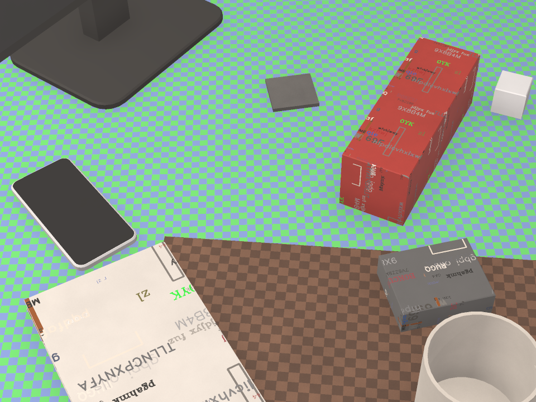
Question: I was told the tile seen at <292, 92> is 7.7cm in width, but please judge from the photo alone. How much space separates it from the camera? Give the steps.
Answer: Actual span ≈ 5.2 cm
Edges: (269, 95), (315, 89)
Span in the image = √((315 - 269)² + (95 - 89)²) = 46 px
Focal length ≈ 970 px
Depth = focal length × actual span / span in the image = 970 × 5.2 / 46 = 109.7 cm
